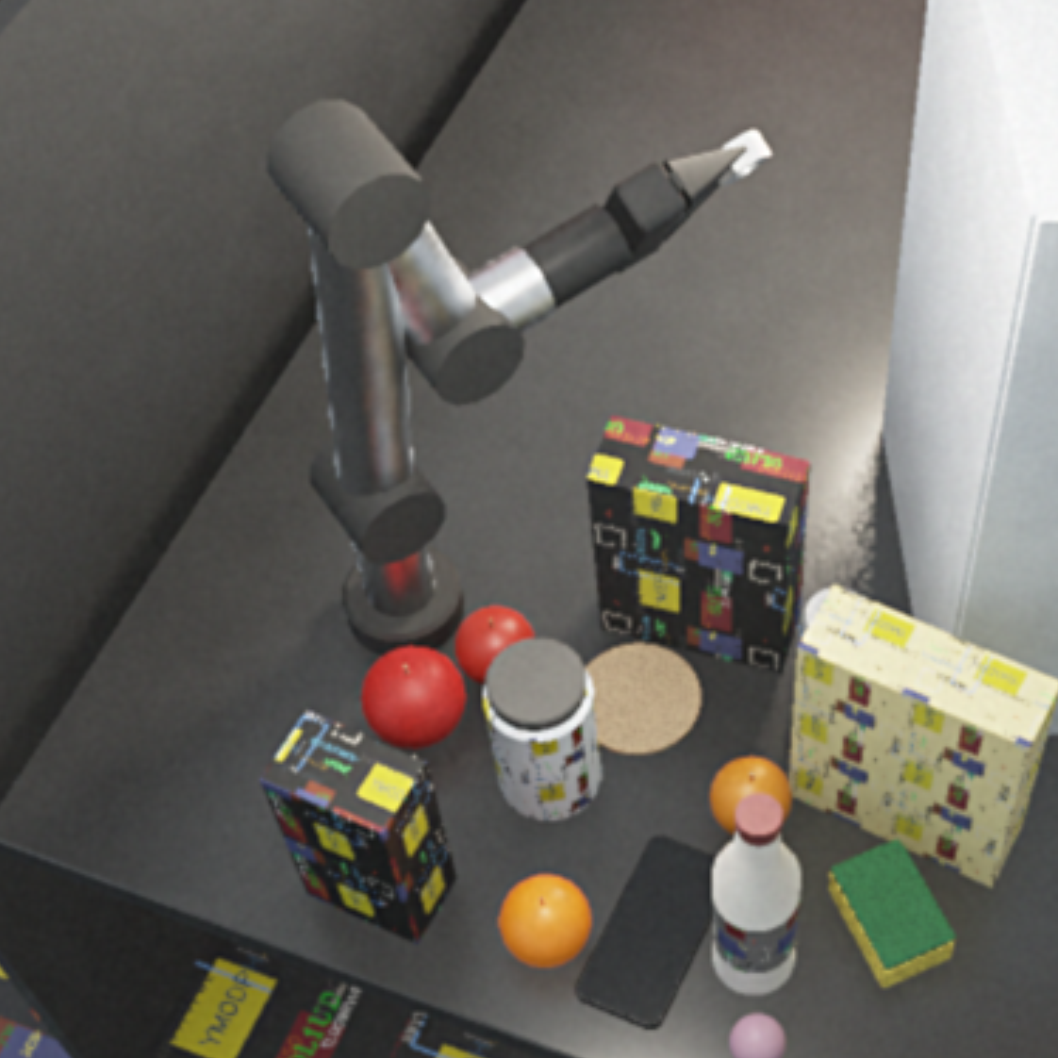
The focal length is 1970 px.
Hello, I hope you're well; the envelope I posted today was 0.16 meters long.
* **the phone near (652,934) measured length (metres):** 0.14
